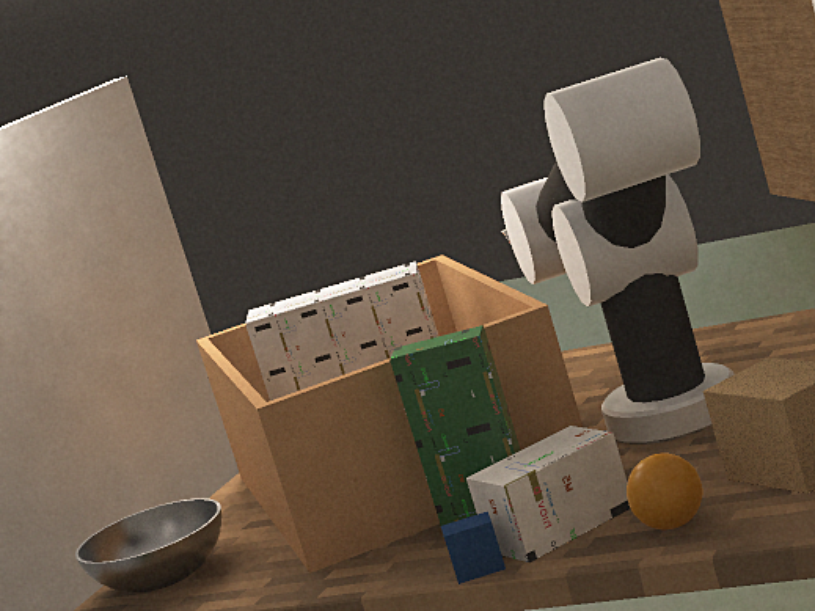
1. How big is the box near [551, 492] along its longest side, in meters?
0.13 metres
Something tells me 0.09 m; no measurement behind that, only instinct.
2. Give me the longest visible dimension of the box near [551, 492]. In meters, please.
0.13 metres
